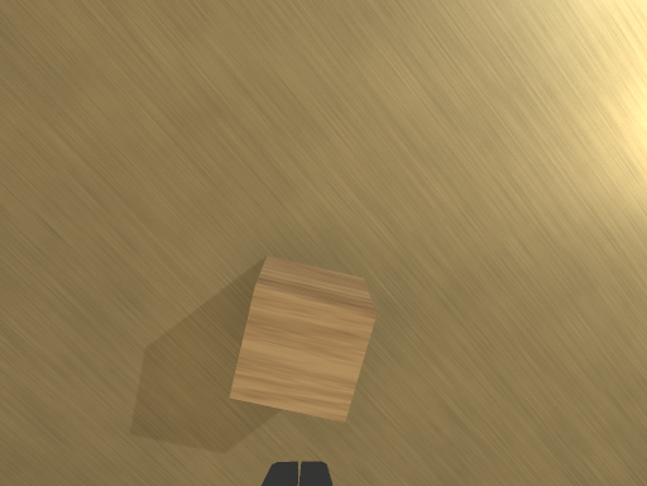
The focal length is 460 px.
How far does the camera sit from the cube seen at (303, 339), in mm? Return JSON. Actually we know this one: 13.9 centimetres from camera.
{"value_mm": 139}

